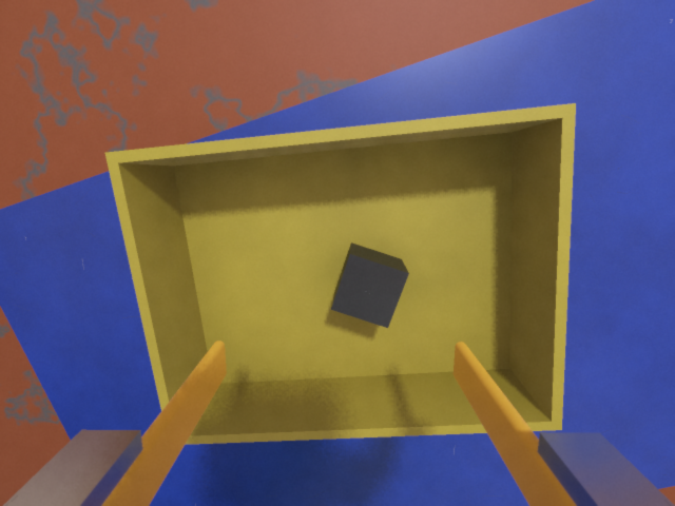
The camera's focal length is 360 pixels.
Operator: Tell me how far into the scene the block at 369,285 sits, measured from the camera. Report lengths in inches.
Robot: About 8.1 inches
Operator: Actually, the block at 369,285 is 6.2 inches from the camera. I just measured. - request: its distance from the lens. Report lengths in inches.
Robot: 6.2 inches
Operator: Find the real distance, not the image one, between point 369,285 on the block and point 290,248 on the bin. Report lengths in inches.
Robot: About 2 inches
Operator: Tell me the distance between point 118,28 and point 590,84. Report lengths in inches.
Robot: About 8.7 inches
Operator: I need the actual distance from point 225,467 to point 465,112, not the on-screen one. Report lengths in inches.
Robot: About 9.5 inches
